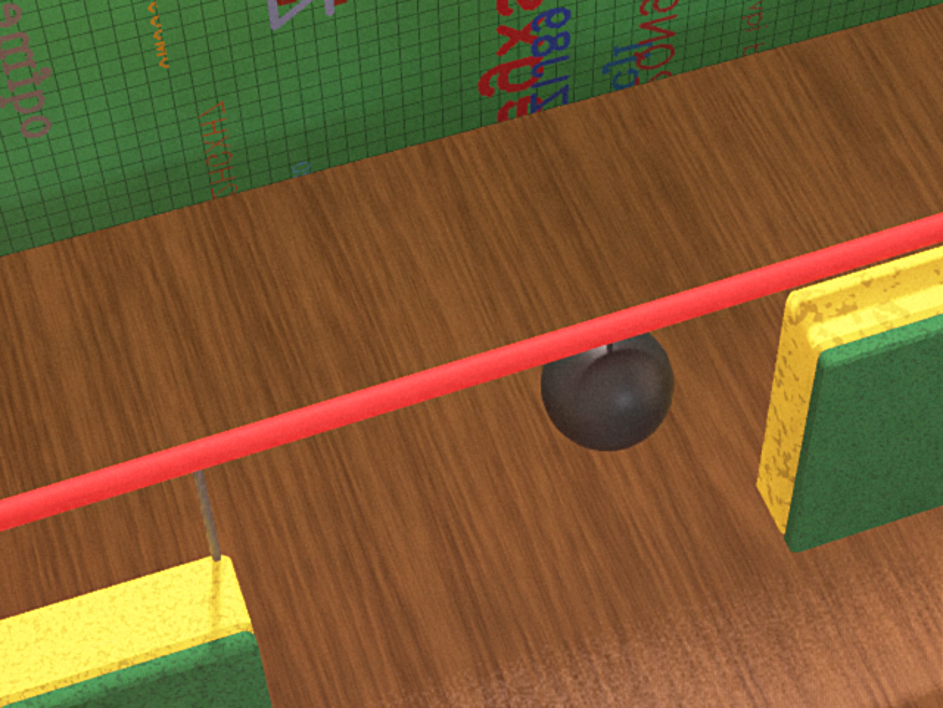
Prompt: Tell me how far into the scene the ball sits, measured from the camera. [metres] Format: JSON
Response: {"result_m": 0.542}

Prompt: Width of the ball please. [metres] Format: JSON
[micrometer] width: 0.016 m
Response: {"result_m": 0.016}

